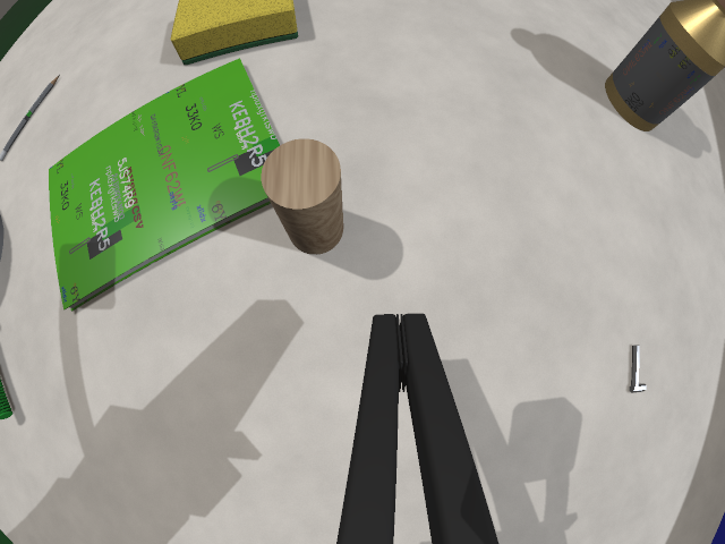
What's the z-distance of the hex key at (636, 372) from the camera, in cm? 19.6 cm
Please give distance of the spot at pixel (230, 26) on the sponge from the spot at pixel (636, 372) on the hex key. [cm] 40 cm
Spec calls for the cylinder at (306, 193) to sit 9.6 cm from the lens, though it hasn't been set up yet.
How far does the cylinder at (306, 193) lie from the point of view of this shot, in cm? 14.3 cm
